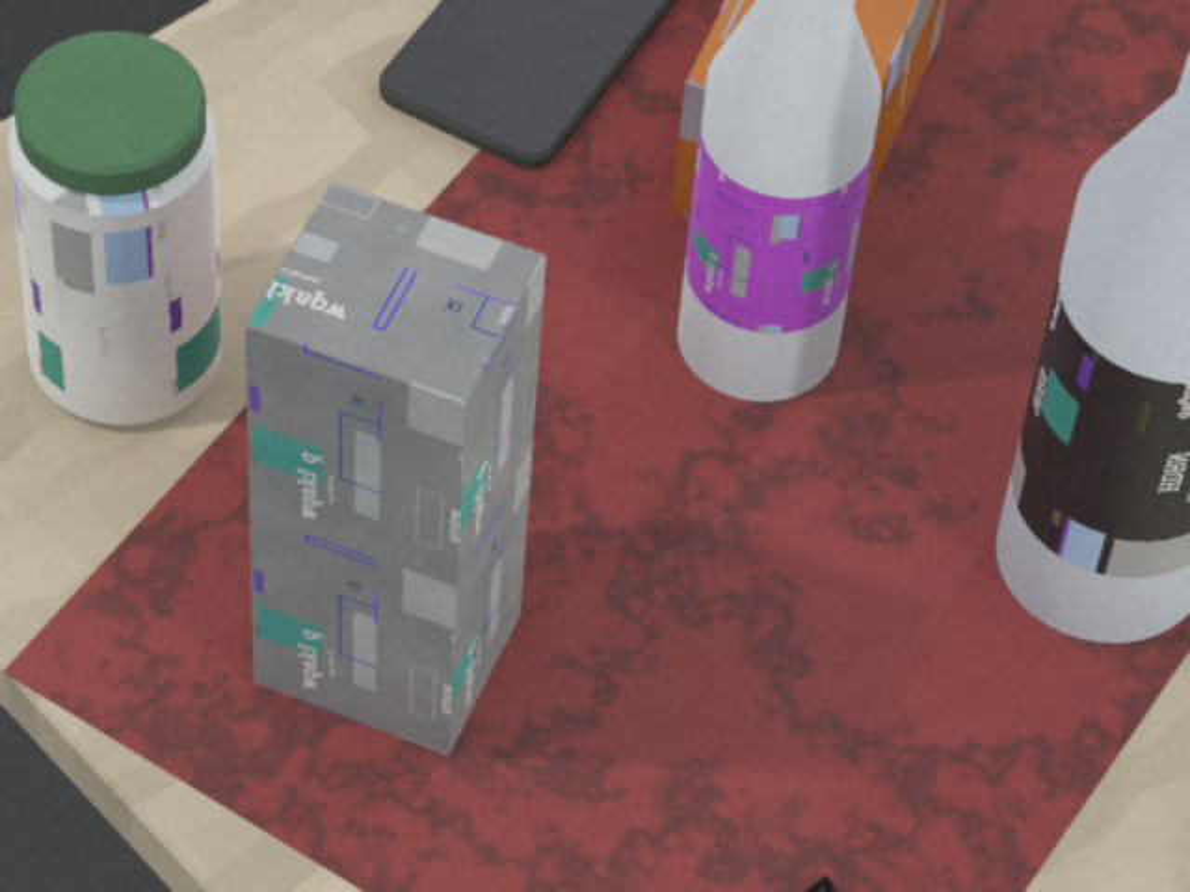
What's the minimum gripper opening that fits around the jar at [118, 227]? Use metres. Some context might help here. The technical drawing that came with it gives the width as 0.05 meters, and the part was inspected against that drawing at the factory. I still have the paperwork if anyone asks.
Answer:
0.05 meters
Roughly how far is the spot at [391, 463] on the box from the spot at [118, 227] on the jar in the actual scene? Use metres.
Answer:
roughly 0.12 meters
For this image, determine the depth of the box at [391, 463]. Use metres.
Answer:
roughly 0.89 meters
